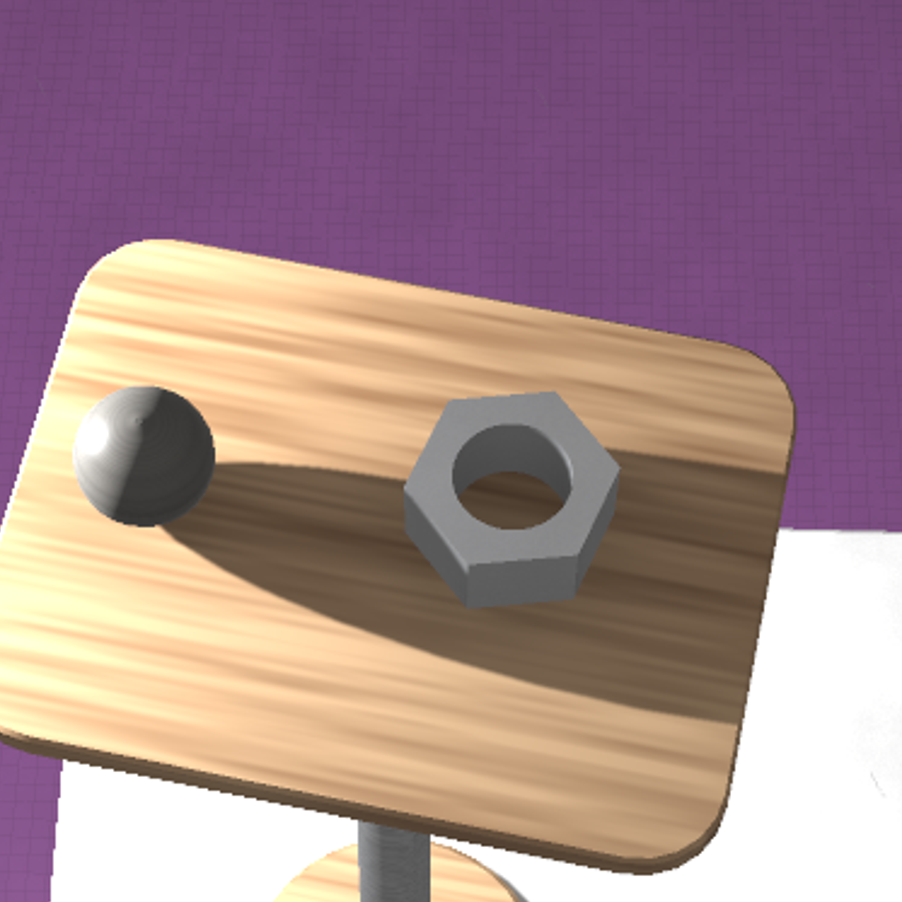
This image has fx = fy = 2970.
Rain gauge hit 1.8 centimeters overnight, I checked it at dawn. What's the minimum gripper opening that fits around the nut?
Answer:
4.3 centimeters.
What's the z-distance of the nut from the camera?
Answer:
62 centimeters.
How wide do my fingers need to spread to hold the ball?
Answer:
2.8 centimeters.
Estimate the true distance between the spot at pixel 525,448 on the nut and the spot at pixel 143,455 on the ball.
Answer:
8 centimeters.
